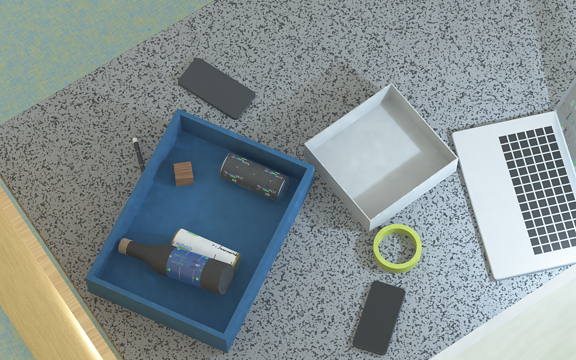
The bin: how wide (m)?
about 0.24 metres
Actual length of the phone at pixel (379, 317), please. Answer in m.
about 0.14 metres
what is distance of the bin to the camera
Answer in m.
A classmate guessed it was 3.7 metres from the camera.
about 3.85 metres
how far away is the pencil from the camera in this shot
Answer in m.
about 3.84 metres
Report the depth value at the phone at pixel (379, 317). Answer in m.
about 3.7 metres
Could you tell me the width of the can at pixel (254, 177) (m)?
about 0.05 metres
